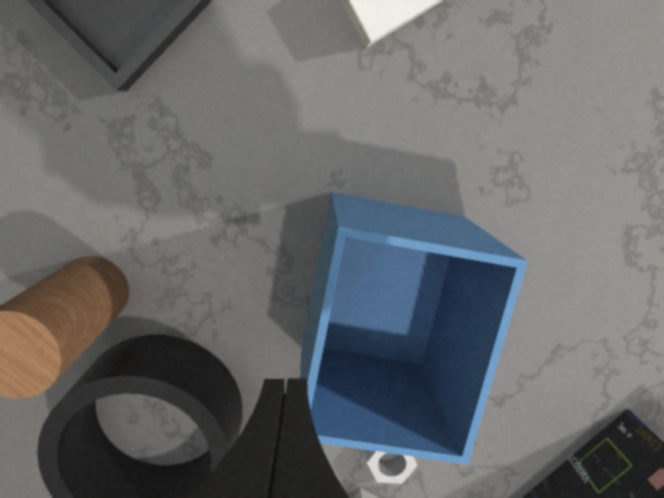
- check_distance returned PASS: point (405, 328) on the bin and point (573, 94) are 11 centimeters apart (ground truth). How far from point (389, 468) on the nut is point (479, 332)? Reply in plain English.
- Straight line: 9.7 centimeters.
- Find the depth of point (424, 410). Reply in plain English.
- It's 18.3 centimeters away.
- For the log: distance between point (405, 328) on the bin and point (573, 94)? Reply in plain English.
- I get 11 centimeters.
